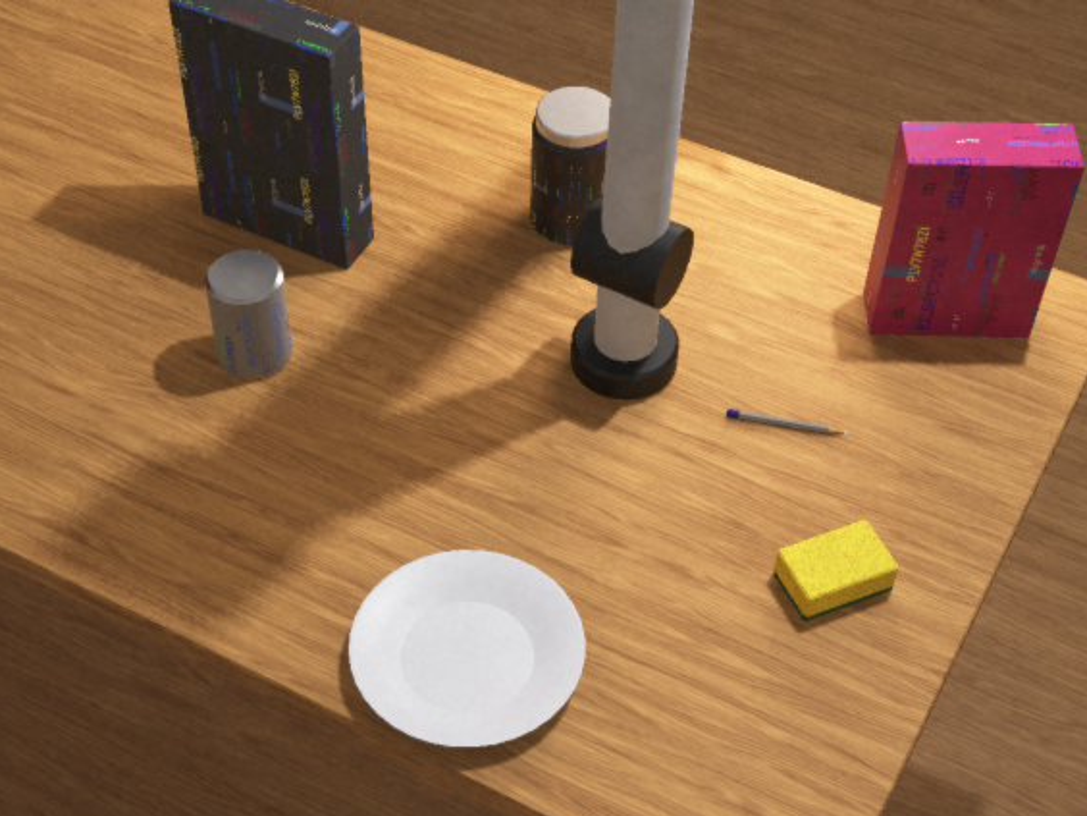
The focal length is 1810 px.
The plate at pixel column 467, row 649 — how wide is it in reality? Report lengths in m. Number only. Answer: 0.2
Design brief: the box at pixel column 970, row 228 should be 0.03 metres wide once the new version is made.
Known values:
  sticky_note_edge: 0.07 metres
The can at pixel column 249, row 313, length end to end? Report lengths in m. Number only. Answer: 0.12
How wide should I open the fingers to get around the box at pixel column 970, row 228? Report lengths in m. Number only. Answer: 0.17
